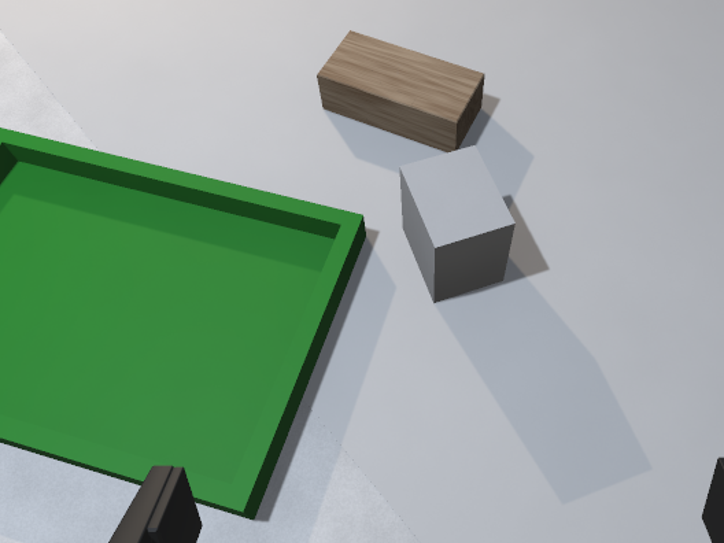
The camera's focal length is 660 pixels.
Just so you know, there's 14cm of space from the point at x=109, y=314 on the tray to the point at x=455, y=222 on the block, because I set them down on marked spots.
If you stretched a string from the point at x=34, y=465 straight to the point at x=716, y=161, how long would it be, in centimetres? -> 30.2cm
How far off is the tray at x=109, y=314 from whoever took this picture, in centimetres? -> 27cm
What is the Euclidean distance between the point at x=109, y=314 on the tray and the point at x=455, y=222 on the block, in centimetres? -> 14cm
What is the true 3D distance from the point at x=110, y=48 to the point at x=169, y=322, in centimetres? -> 16.5cm
